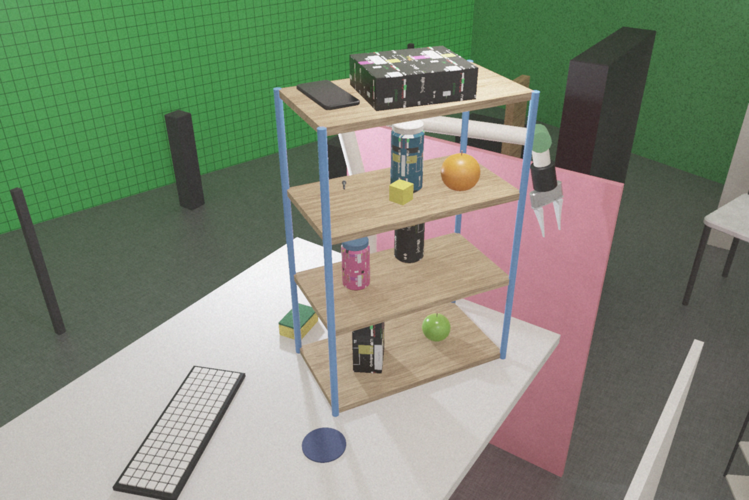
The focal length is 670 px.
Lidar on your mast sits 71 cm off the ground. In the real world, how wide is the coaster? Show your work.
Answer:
Depth ≈ 137.9 cm
Edge pixels: (302, 445), (346, 445)
Apparent span = 346 - 302 = 44 px
True span = depth * apparent span / focal length = 137.9 * 44 / 670 = 9.1 cm
